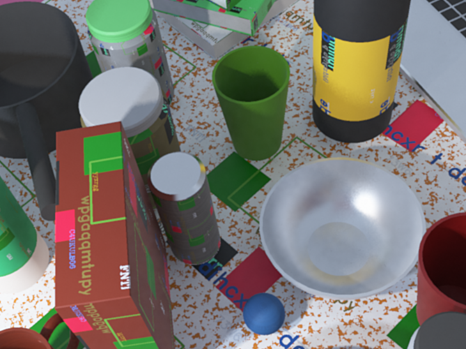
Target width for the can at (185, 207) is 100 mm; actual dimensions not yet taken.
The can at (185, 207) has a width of 50 mm.
